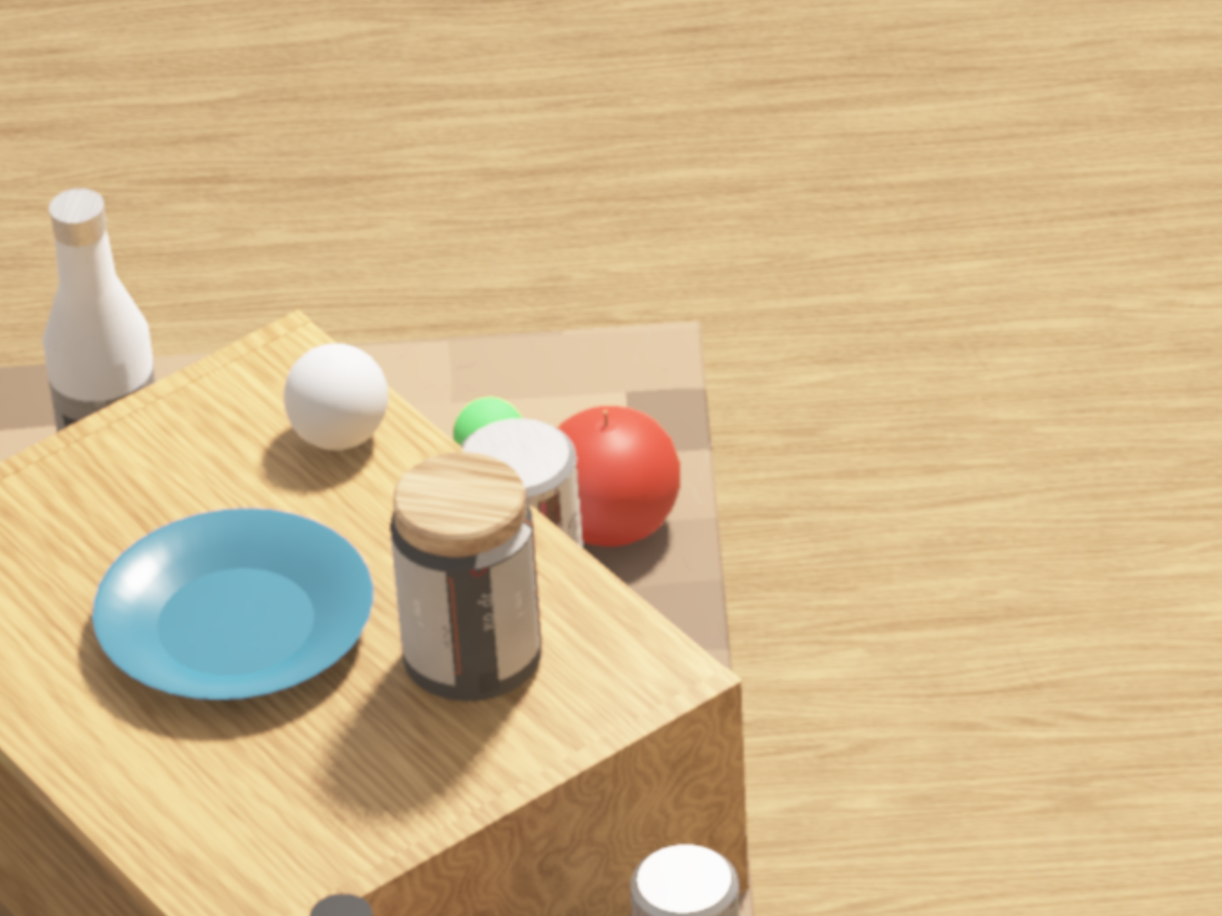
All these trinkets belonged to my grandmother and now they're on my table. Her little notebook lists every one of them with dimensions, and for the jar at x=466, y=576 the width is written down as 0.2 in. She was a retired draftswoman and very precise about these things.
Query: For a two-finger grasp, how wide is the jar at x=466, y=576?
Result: It looks closer to 0.2 ft, so I'd double-check that 0.2 in.
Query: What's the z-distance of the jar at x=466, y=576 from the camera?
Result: 8.1 ft
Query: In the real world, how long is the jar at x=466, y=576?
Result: 0.4 ft
